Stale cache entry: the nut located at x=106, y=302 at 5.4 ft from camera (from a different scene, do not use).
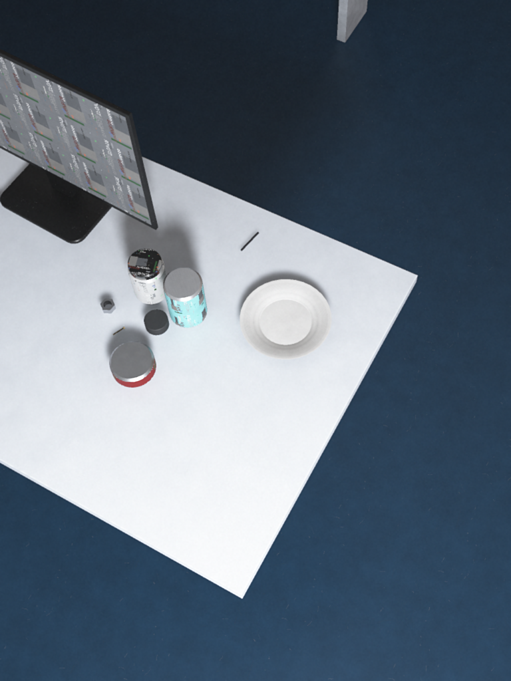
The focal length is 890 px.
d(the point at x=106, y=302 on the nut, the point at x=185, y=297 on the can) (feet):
0.7
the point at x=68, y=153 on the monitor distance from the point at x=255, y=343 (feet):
1.7
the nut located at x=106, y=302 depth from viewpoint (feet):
5.8
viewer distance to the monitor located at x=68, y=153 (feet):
5.6
